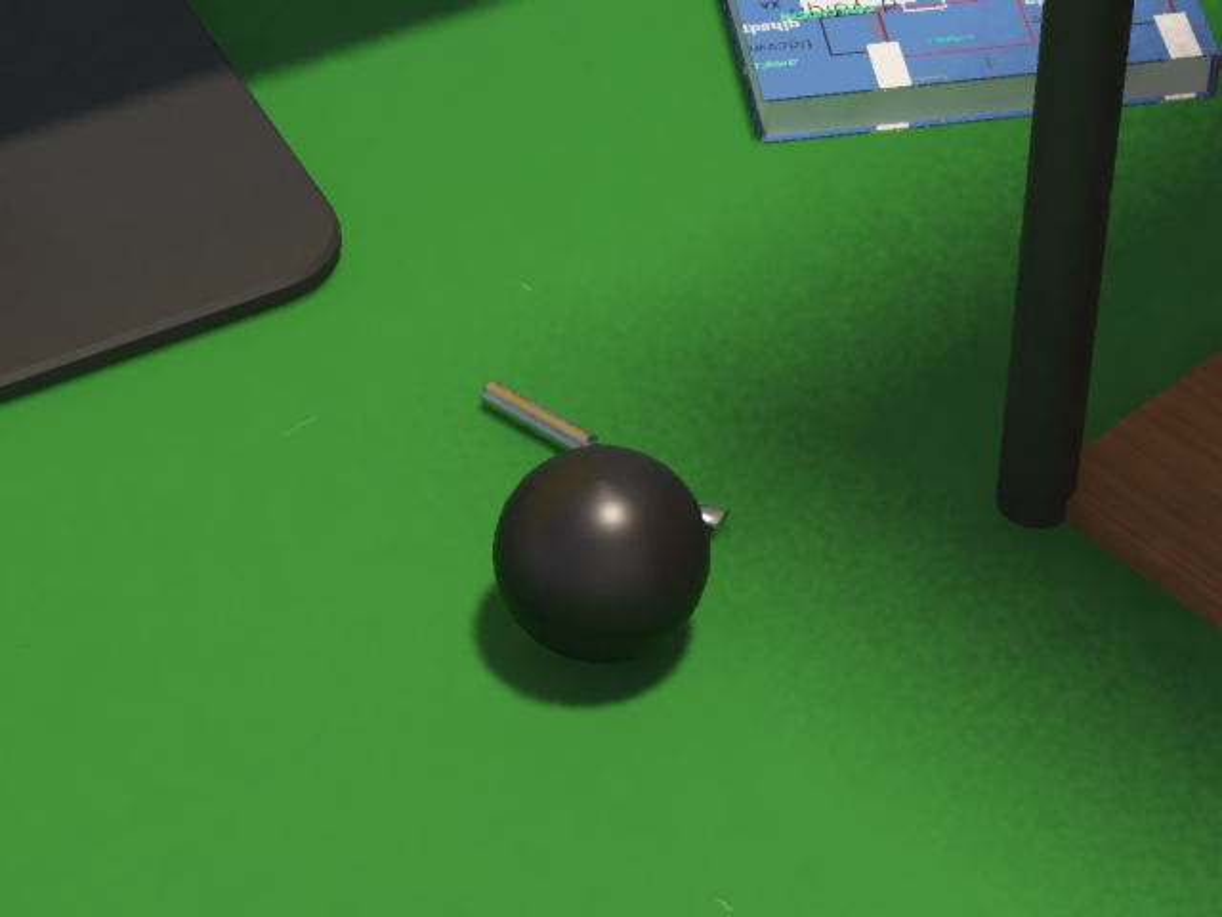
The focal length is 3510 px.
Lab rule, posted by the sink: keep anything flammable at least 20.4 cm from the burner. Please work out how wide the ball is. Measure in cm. 5.5 cm
